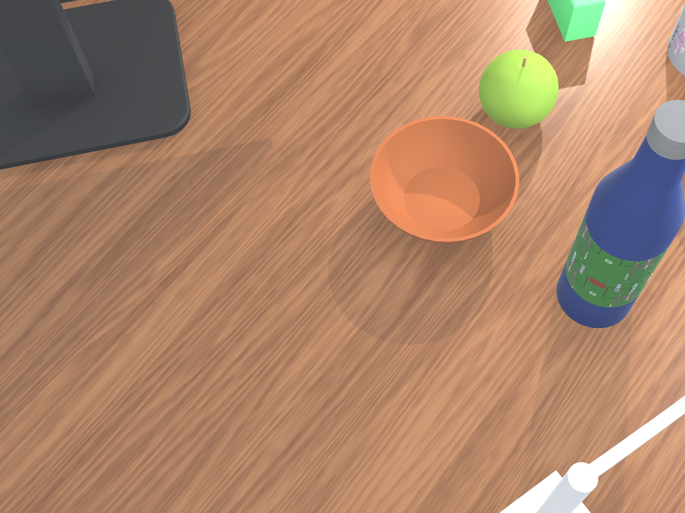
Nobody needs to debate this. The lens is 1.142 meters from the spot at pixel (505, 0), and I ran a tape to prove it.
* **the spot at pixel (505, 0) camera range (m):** 1.142
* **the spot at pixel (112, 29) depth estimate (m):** 1.128
